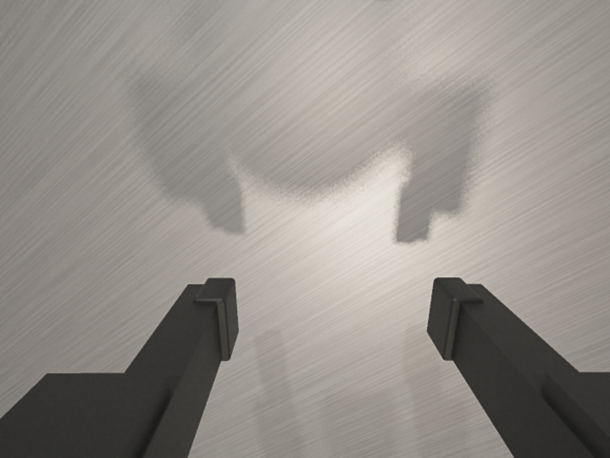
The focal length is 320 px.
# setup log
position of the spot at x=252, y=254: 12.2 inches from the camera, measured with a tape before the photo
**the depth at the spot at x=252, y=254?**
12.2 inches

